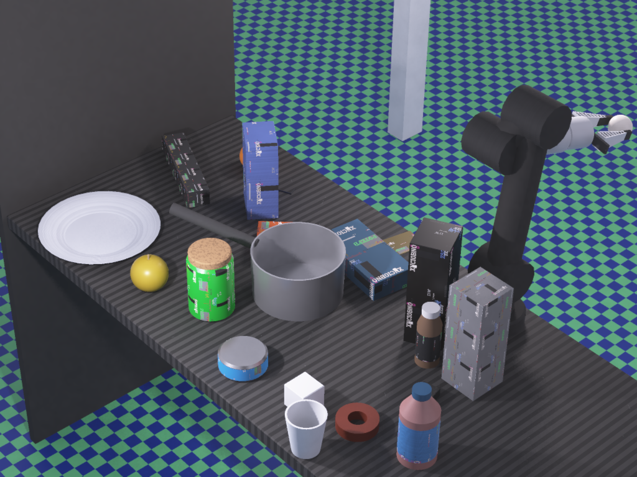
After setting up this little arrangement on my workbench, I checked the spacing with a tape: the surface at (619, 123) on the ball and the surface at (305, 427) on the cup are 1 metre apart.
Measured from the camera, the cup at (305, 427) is 3.1 metres away.
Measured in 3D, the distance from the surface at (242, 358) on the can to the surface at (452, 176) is 2.2 metres.
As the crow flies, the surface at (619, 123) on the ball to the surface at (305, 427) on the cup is 1 metre.
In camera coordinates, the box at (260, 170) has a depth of 3.6 metres.
